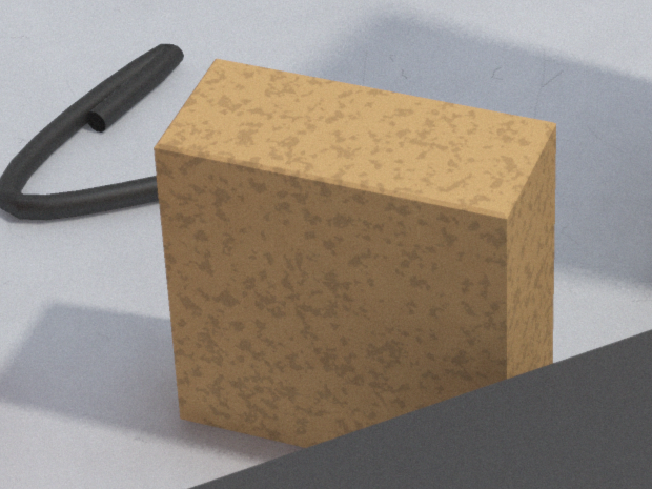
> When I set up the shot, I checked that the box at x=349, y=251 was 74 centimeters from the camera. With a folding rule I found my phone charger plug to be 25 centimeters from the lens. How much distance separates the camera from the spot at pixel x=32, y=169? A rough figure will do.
That's 89 centimeters.
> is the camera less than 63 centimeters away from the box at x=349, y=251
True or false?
false
